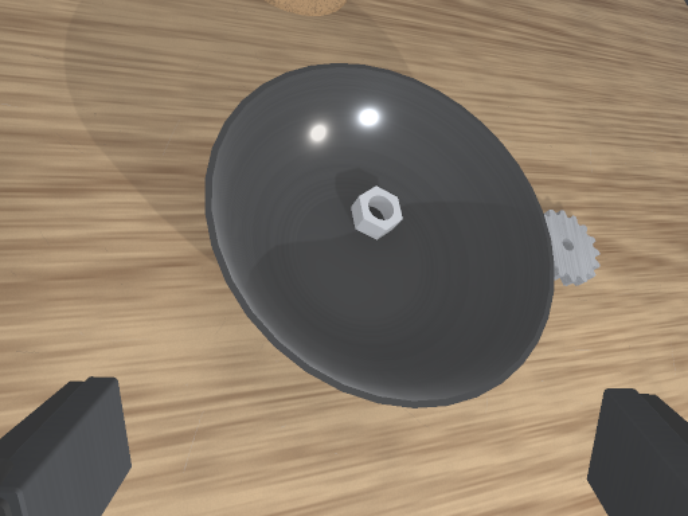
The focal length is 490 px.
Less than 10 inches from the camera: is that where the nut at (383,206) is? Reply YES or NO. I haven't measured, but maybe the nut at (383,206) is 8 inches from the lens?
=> NO
